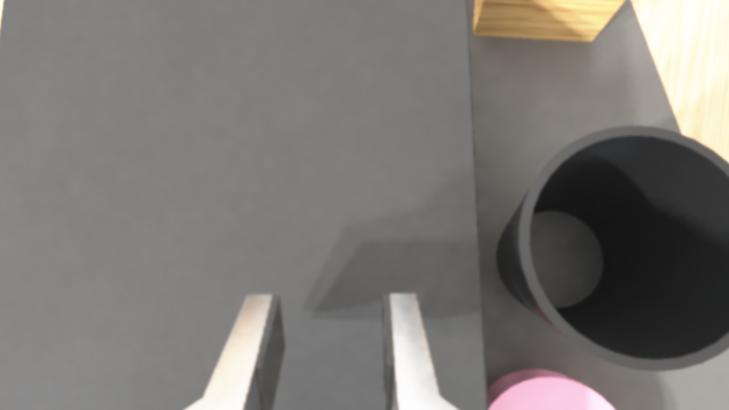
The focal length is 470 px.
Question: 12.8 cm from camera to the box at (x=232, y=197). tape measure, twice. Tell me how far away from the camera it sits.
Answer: 12.8 cm

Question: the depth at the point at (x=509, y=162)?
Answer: 17.1 cm

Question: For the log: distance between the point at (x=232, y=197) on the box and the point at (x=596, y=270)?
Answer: 12.1 cm

